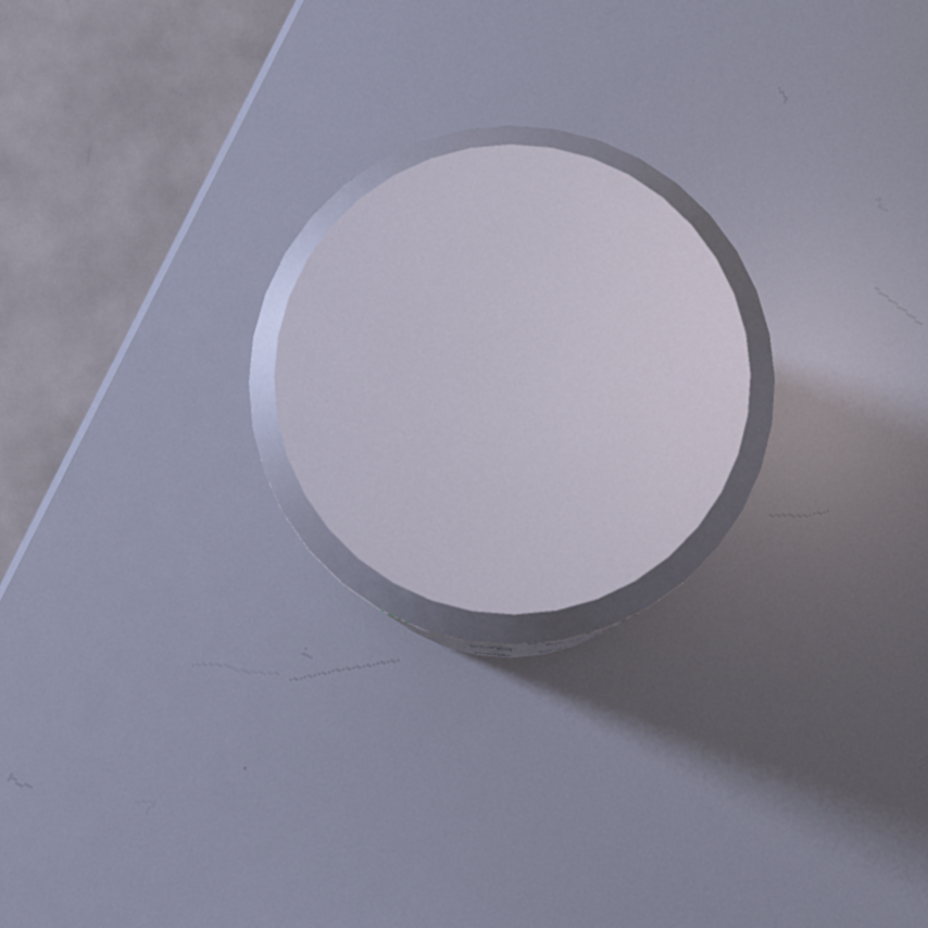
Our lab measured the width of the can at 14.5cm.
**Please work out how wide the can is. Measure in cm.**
14.5cm

